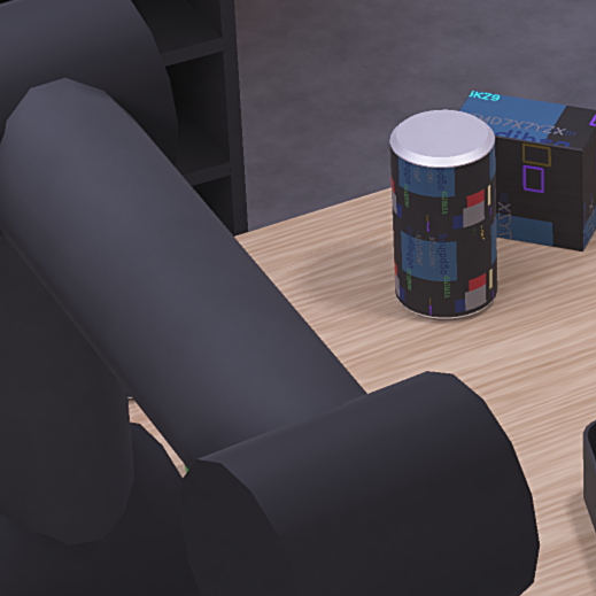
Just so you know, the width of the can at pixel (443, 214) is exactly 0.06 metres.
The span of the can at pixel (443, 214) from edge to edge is 0.06 metres.
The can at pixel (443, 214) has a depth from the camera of 2.34 metres.
